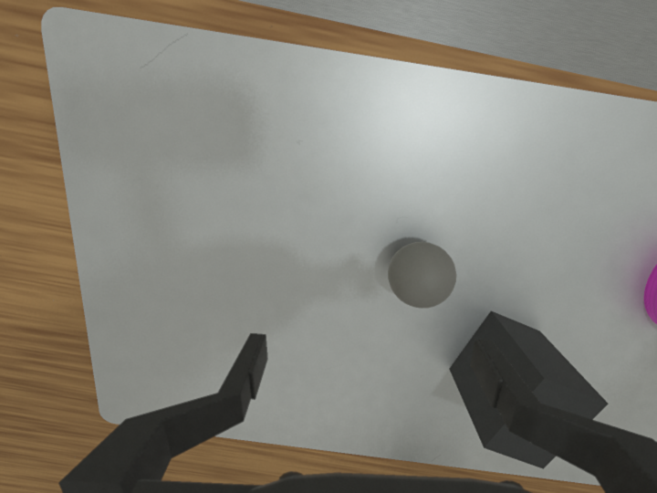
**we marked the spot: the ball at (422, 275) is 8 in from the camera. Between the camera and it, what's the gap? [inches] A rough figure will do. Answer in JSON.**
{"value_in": 8}

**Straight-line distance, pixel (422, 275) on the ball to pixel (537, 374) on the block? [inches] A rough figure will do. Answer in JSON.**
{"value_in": 4}

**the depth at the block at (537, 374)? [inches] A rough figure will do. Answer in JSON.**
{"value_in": 8}

